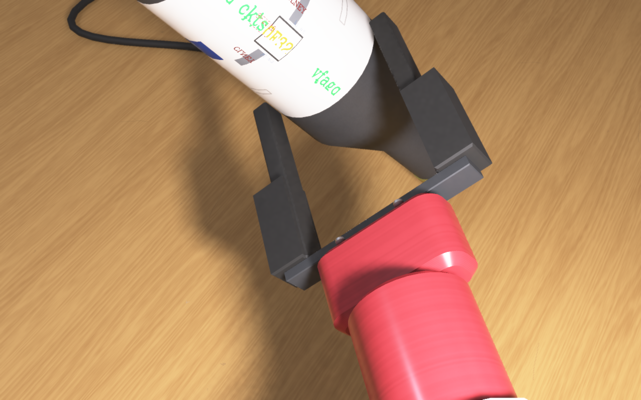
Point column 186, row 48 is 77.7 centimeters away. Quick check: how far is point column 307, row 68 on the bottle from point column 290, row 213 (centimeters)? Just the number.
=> 9.2
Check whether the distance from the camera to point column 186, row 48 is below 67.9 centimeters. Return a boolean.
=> False
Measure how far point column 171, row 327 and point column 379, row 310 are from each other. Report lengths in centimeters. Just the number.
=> 25.1
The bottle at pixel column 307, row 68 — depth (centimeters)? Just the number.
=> 46.2
